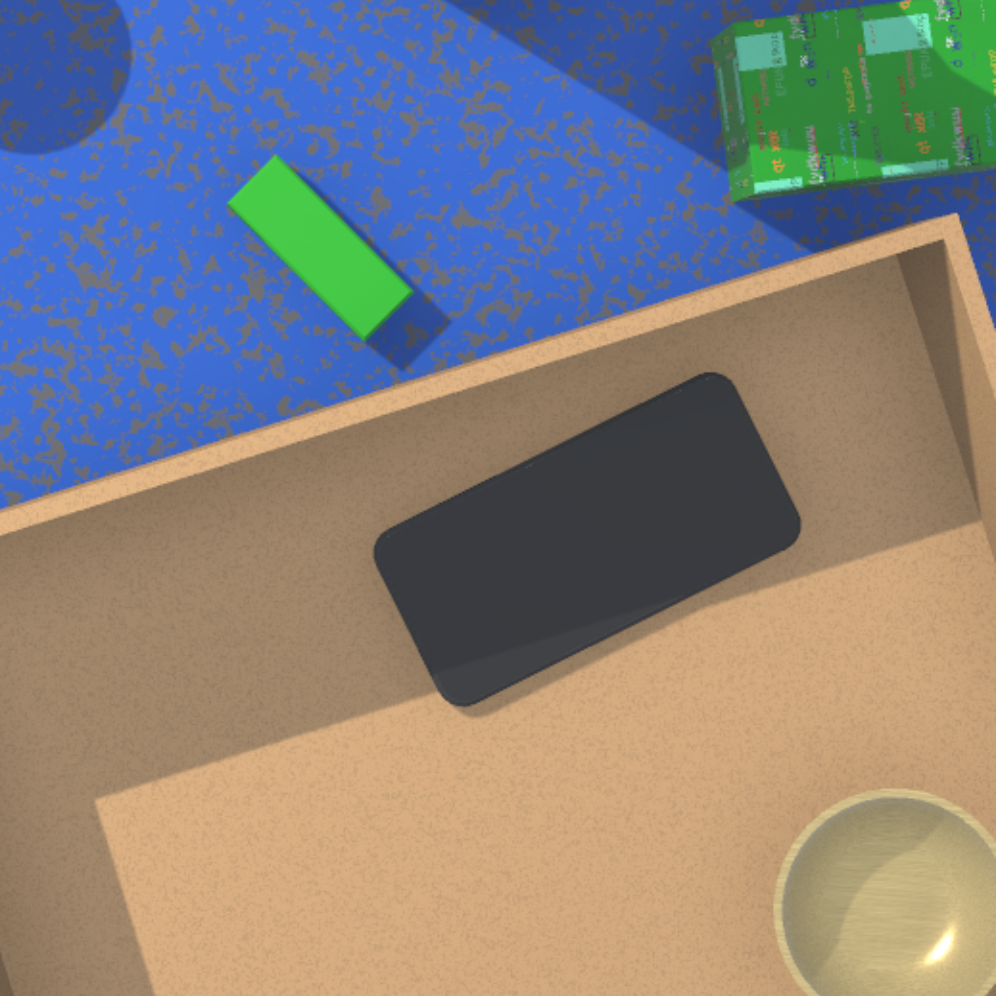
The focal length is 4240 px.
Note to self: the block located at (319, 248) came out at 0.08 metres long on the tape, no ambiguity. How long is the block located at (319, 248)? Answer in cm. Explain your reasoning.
Real span ≈ 8.0 cm (your figure)
There's nothing to calculate: the length is 8.0 cm.
